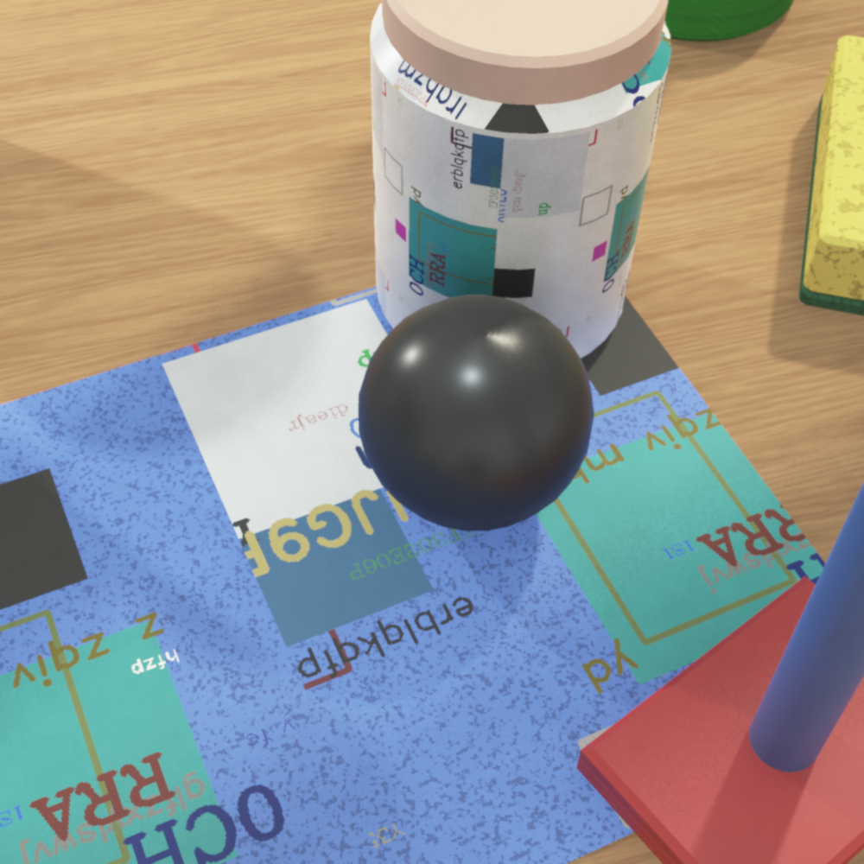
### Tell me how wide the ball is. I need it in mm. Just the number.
64

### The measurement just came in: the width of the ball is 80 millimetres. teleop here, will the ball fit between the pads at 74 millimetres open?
No

